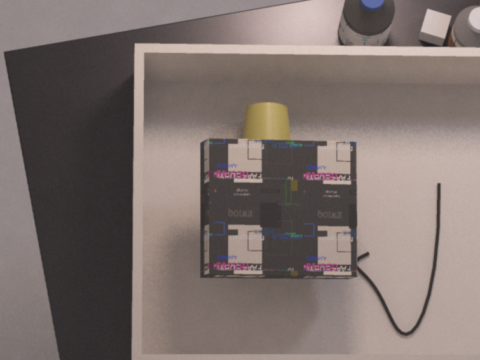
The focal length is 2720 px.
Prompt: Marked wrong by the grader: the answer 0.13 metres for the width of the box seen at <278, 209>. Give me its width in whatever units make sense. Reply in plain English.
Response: I'd estimate 0.19 metres.

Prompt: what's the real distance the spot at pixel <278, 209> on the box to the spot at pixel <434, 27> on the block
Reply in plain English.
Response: My estimate is 0.35 metres.

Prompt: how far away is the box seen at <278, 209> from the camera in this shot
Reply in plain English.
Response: It's about 3.3 metres away.

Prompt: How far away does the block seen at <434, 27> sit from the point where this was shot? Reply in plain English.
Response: Somewhere near 3.49 metres.

